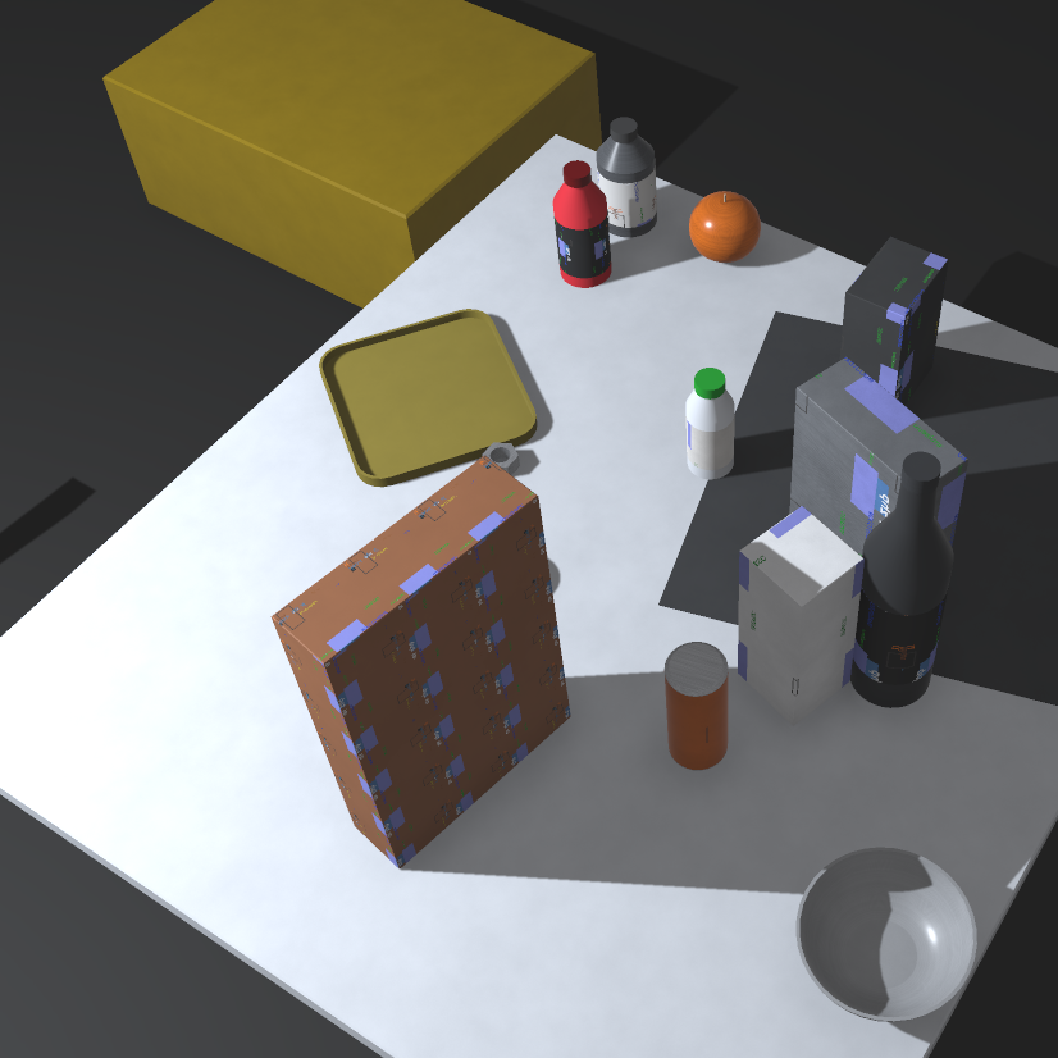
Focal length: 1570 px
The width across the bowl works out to 0.14 metres.
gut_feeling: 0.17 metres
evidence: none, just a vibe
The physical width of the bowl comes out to 0.14 metres.
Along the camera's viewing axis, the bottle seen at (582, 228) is 1.7 metres out.
